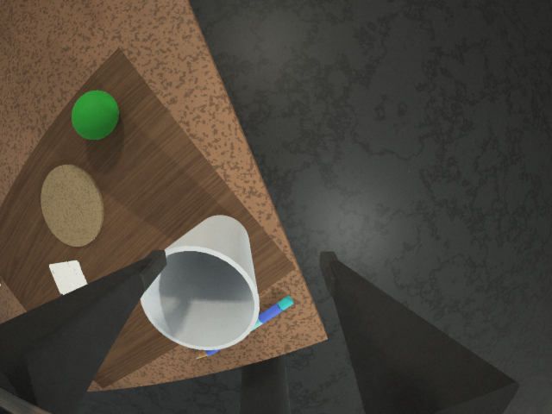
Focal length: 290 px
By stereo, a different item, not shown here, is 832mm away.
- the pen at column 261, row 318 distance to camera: 281mm
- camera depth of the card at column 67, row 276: 273mm
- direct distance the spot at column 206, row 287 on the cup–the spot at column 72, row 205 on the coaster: 173mm
